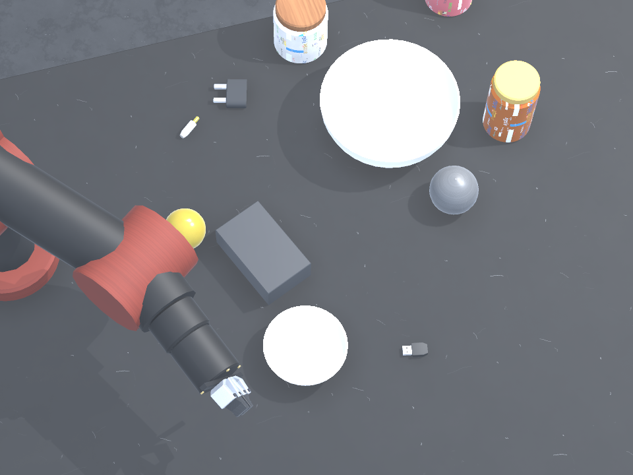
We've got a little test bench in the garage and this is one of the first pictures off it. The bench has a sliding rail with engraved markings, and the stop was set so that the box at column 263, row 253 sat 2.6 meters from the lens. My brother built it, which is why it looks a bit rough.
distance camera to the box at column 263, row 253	2.6 meters
